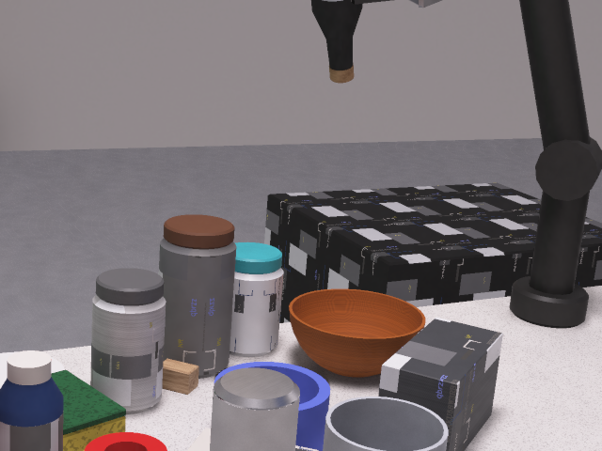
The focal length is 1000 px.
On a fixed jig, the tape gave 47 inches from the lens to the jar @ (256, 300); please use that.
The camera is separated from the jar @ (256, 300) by 47 inches.
